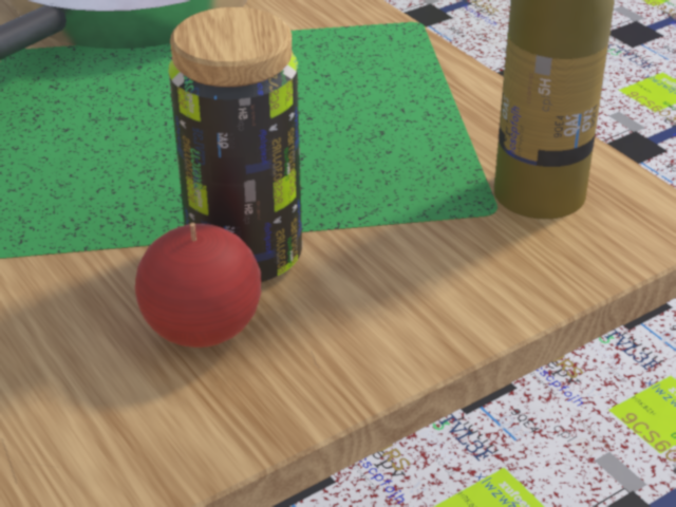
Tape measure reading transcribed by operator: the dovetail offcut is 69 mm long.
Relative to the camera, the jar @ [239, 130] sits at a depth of 660 mm.
